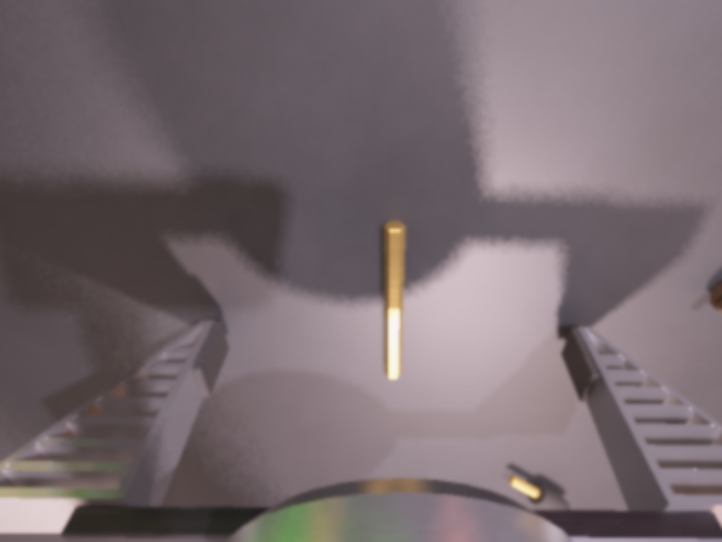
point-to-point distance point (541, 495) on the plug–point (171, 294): 6.8 inches
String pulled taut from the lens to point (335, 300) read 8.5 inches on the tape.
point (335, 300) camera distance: 8.5 inches
